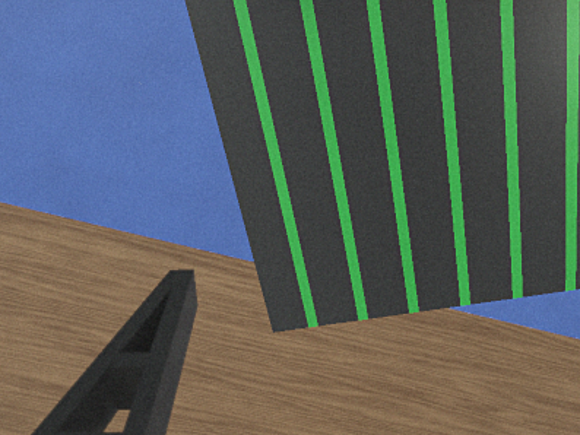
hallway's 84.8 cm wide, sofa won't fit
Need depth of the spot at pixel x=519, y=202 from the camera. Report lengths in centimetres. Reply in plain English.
The camera is 43.9 cm from the spot at pixel x=519, y=202.

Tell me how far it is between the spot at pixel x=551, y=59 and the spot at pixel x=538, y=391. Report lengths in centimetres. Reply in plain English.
133.3 cm

